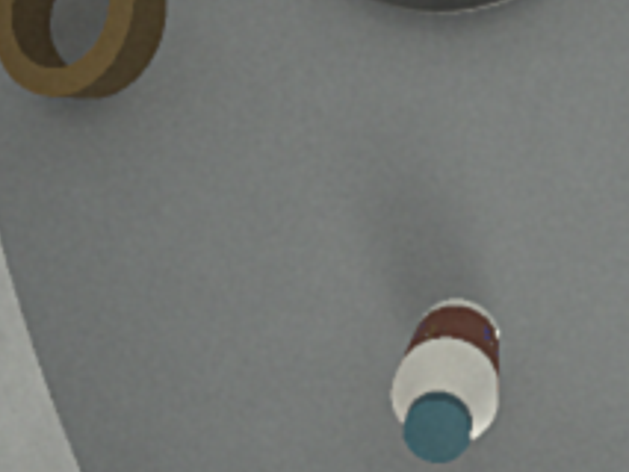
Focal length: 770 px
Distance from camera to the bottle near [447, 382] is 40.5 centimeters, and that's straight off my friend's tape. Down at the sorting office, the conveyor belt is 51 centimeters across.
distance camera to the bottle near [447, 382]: 40.5 centimeters
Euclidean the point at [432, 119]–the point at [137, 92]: 23.4 centimeters
